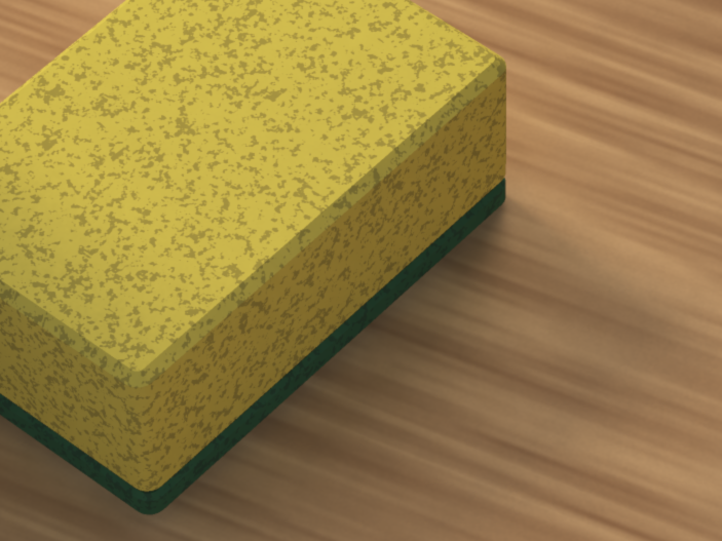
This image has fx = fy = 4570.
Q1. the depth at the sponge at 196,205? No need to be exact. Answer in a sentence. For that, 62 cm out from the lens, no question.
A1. It's 62 cm, as stated.

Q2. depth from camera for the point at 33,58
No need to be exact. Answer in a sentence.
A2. It's 68 cm away.

